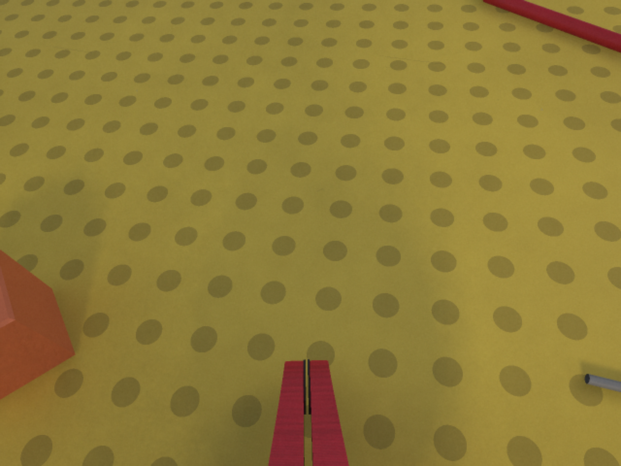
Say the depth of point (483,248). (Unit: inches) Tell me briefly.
Estimated at 7.3 inches.

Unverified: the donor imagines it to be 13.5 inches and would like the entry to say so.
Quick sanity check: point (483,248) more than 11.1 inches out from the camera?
no

